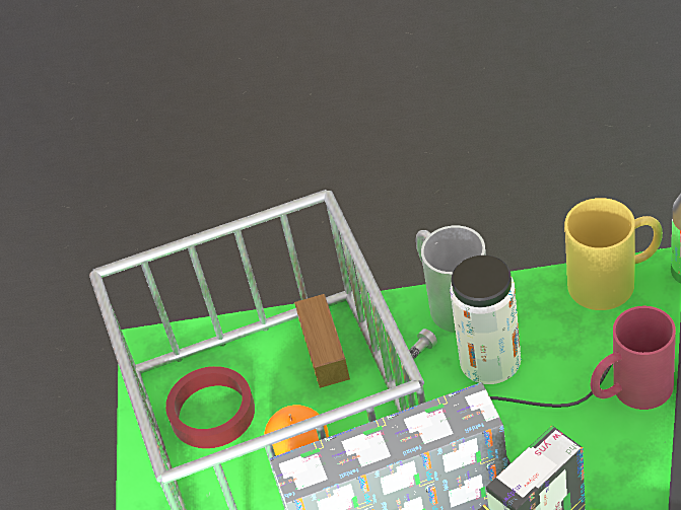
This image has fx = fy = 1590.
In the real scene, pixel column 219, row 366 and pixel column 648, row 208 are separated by 1.3 m, point to point.
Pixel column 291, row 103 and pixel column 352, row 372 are 1.5 m apart.
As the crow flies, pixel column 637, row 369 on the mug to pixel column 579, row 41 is 1.7 m.
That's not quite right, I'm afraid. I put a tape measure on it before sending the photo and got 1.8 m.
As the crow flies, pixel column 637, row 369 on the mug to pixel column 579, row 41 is 1.8 m.
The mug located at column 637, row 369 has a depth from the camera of 1.8 m.
